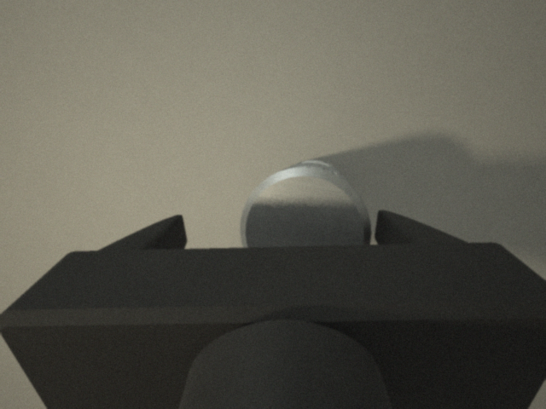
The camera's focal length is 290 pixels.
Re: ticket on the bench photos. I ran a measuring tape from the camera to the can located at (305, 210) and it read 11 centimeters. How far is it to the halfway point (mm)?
Going by the figure you gave, it's 55 mm.
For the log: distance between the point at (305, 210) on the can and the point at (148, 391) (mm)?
It comes to 72 mm.
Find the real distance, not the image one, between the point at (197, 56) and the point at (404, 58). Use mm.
Straight line: 136 mm.
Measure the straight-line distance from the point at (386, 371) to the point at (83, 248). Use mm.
Straight line: 262 mm.
